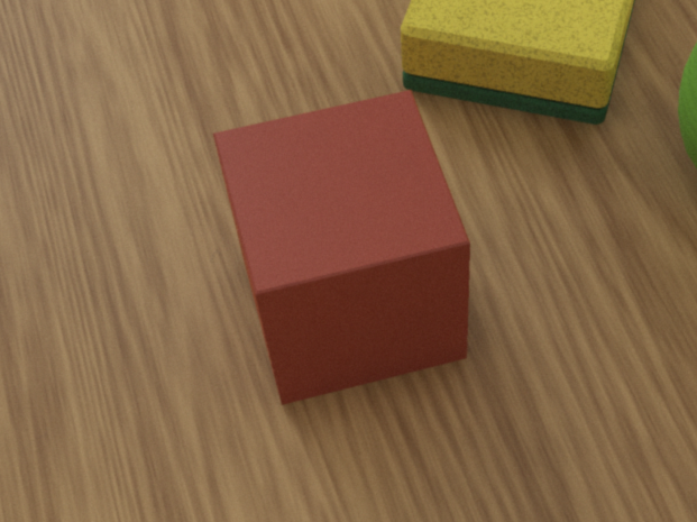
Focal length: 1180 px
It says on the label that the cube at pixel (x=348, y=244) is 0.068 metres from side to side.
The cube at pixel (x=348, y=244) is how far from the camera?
approximately 0.362 metres
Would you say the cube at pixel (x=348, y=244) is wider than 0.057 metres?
yes
